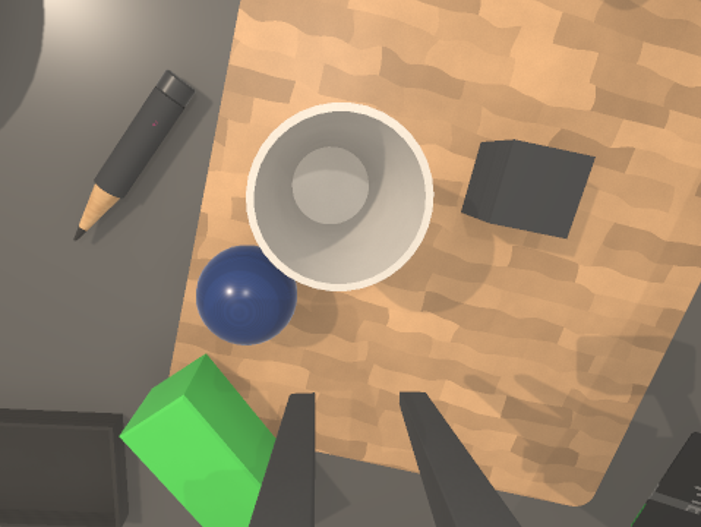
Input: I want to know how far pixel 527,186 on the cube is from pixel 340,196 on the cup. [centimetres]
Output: 9.7 cm
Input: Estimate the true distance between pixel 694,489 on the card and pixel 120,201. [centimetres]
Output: 43.5 cm
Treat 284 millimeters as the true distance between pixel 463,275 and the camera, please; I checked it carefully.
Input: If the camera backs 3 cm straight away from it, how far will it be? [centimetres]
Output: 31.4 cm
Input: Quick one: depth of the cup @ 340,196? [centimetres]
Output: 25.9 cm
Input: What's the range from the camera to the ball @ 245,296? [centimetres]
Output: 21.4 cm
